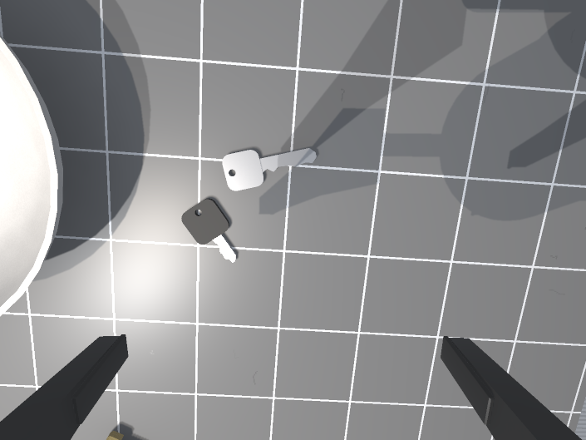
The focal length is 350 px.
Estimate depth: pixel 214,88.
Around 0.193 m
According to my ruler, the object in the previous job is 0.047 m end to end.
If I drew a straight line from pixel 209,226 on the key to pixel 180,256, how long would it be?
Around 0.027 m
